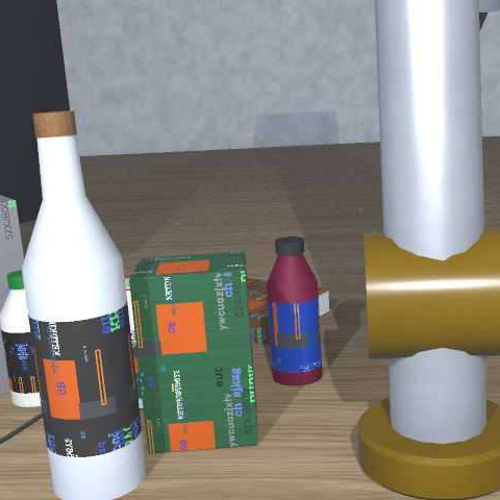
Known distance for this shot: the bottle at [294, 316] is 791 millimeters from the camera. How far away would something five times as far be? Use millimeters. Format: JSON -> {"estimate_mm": 3955}
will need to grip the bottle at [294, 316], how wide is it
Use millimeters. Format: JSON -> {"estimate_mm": 50}
